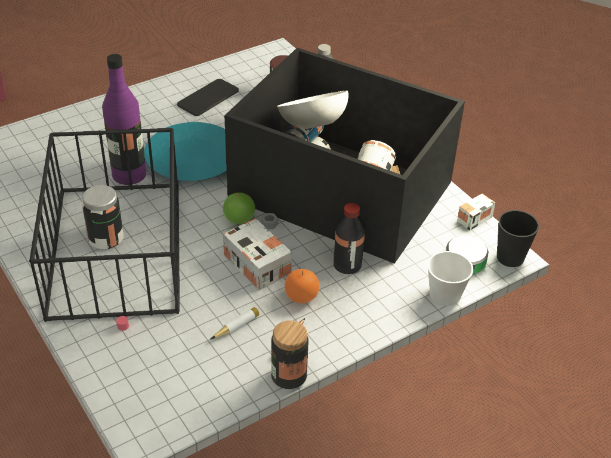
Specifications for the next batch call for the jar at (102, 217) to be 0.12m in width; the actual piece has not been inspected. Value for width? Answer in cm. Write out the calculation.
Depth ≈ 185.9 cm
Edge pixels: (84, 220), (120, 214)
Size in the image = √((120 − 84)² + (220 − 214)²) = 36 px
Focal length ≈ 940 px
Physical size = depth × size in the image / focal length = 185.9 × 36 / 940 = 7.1 cm
